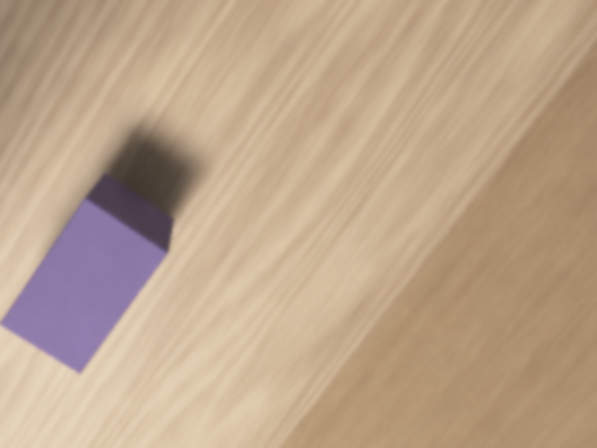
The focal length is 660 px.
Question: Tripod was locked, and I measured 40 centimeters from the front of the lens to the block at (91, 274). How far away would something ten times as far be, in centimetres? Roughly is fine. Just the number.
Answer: 400

